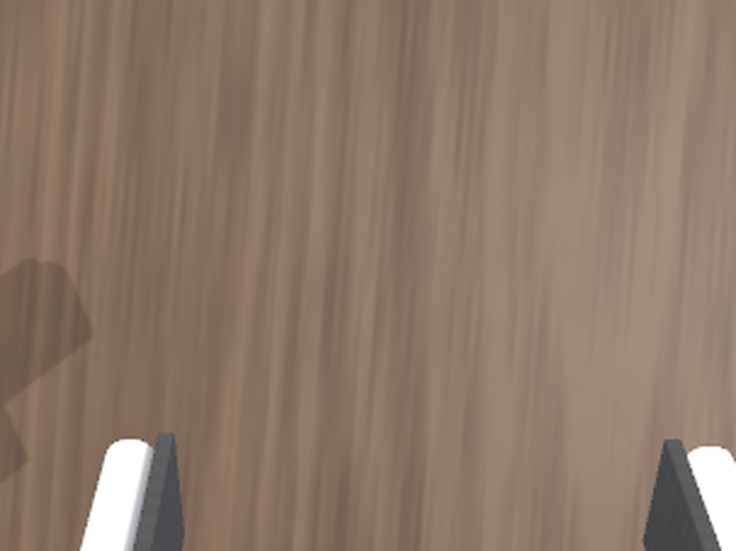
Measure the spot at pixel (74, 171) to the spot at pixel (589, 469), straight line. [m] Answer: 0.176
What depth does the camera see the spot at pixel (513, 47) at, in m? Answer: 0.32
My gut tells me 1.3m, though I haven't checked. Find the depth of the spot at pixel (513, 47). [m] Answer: 0.32
